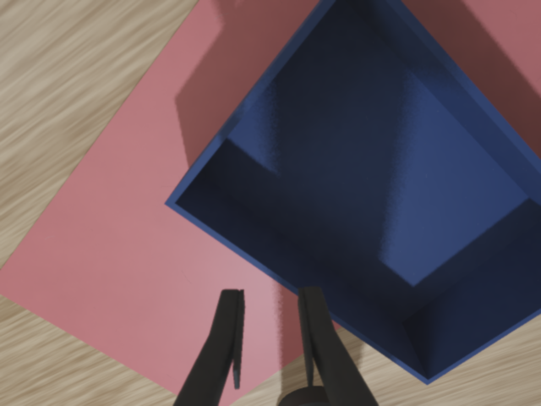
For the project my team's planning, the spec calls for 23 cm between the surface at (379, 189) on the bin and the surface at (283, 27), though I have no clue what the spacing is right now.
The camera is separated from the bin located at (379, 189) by 25.5 cm.
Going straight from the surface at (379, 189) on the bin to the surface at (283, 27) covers 13.4 cm.
